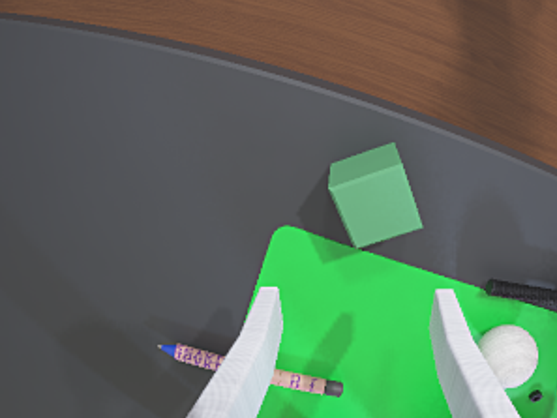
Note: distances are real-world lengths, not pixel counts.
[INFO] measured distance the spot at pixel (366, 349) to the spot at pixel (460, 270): 0.079 metres
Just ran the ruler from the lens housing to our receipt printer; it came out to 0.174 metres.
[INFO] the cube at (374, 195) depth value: 0.157 metres
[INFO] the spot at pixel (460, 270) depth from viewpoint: 0.202 metres
